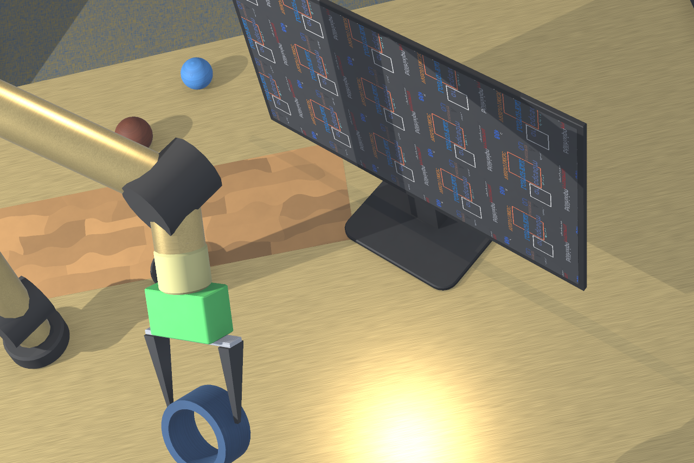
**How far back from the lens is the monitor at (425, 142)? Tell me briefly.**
That's 1.81 m.

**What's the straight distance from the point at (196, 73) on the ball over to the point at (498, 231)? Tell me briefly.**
Approximately 0.68 m.

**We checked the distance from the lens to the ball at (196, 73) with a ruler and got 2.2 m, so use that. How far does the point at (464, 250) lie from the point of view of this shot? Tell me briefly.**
That's 1.95 m.

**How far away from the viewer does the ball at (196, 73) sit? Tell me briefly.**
Based on your figure, 2.2 m.

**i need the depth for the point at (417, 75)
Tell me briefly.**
1.65 m from the camera.

